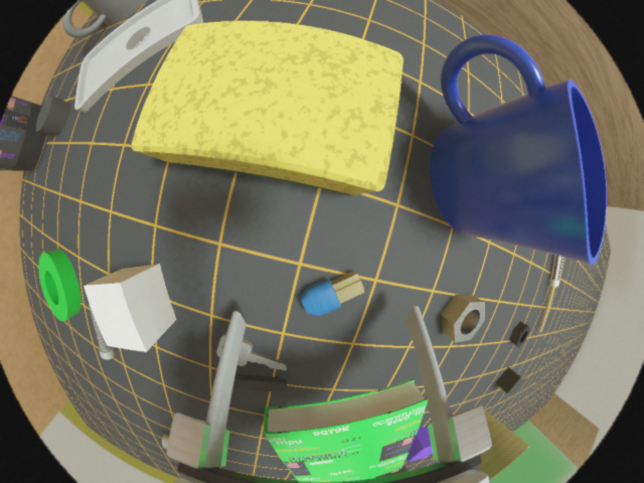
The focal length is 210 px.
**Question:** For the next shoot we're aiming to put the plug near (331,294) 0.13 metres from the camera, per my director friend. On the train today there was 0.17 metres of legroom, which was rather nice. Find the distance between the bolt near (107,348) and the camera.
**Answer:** 0.097 metres

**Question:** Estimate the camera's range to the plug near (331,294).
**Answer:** 0.108 metres

